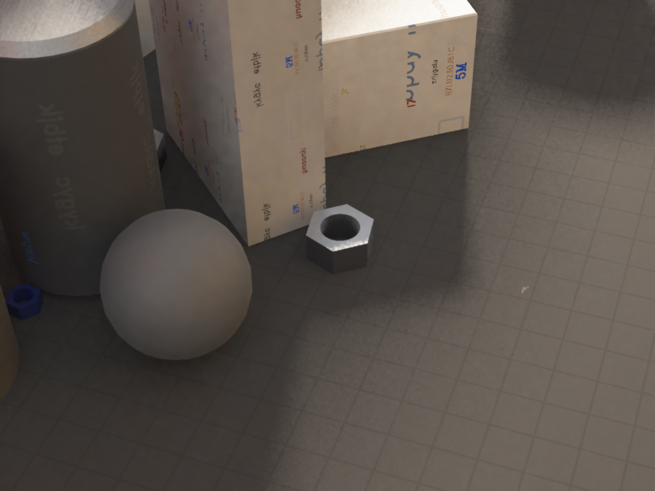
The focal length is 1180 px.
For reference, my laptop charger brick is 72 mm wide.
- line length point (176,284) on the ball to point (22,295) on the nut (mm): 93
